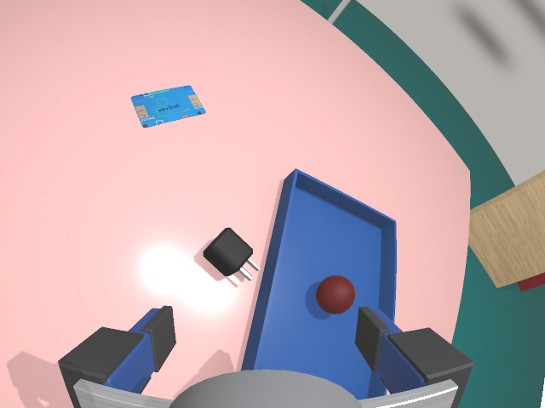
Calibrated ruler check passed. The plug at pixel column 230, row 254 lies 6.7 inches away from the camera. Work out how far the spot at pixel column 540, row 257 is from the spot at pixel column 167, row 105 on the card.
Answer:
approximately 69.1 inches
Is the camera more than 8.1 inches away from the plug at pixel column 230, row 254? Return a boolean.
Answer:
false
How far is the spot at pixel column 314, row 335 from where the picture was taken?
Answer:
approximately 7.8 inches
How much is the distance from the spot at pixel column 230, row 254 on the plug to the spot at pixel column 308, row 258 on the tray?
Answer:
approximately 3.1 inches
